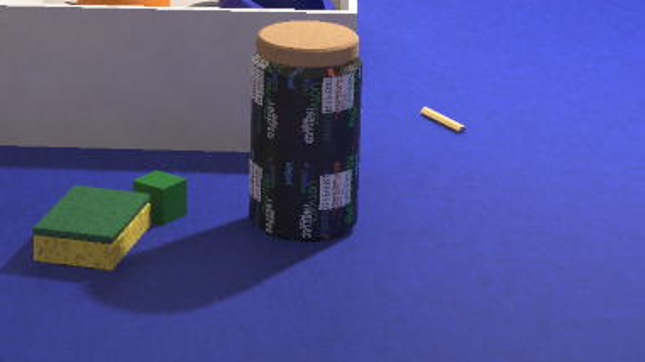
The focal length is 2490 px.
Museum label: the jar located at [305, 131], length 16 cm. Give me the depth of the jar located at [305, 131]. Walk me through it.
True size ≈ 16.0 cm (given)
Opposite edges: (303, 241), (307, 21)
Size in pixels = √((307 - 303)² + (241 - 21)²) = 220 px
Depth = focal length × true size / size in pixels = 2490 × 16.0 / 220 = 181.1 cm
